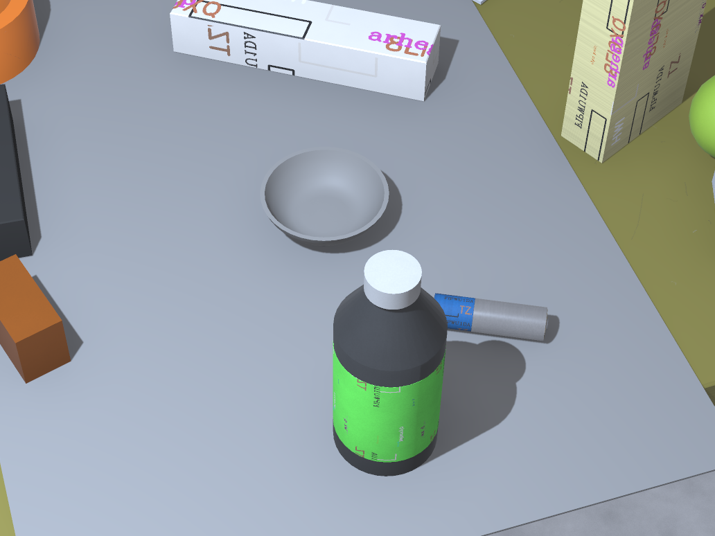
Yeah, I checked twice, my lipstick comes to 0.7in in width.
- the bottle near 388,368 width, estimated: 2.4in.
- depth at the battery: 36.5in.
